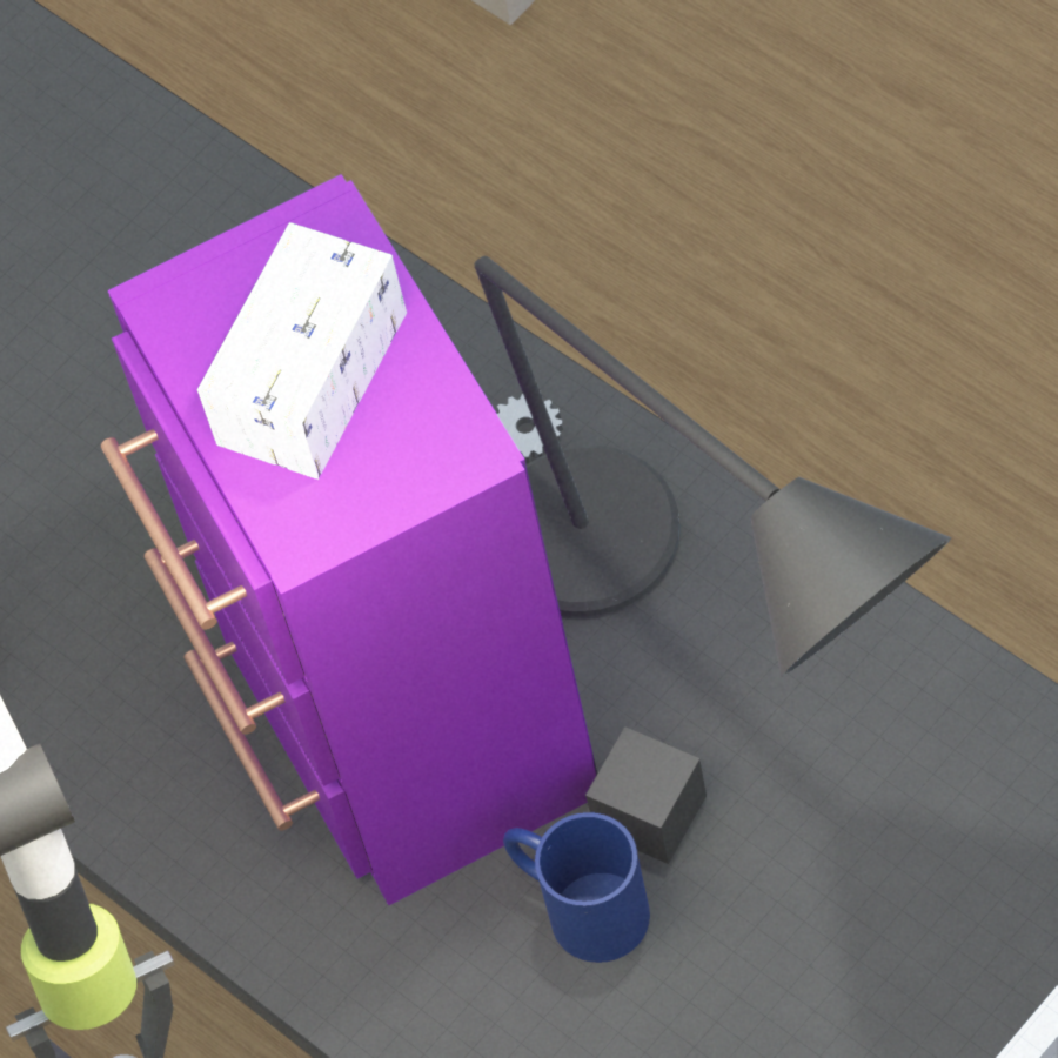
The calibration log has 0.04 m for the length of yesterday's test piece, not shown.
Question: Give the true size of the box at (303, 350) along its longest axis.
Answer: Approximately 0.15 m.

